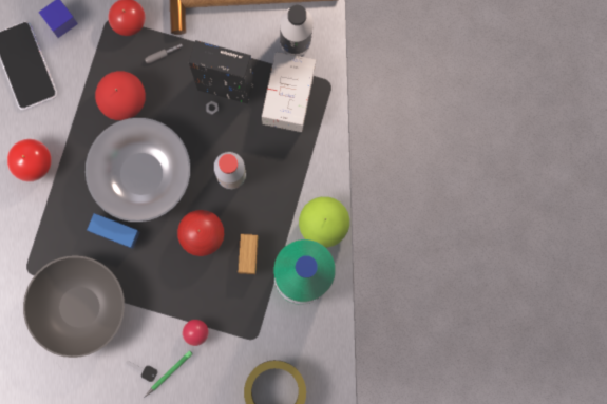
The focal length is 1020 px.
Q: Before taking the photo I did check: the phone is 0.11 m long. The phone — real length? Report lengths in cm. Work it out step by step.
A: Physical span = 11.0 cm, as given
Answer: 11.0 cm
